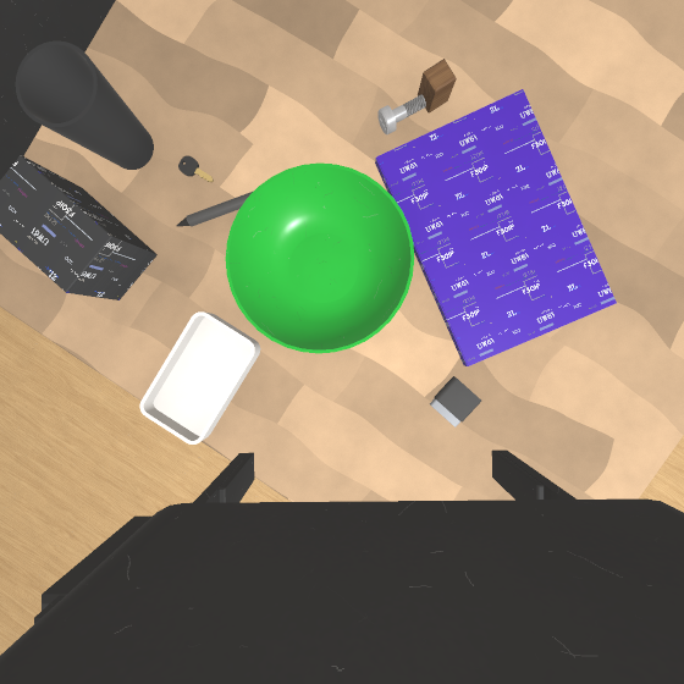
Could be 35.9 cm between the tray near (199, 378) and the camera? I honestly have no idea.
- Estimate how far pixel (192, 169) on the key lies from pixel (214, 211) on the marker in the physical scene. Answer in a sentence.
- They're about 5.3 cm apart.
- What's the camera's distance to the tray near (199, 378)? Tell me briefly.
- 35.3 cm, roughly.
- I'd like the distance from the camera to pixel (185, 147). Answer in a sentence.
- Pixel (185, 147) sits about 35.2 cm away.
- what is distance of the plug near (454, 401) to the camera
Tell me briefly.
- Somewhere near 33.5 cm.
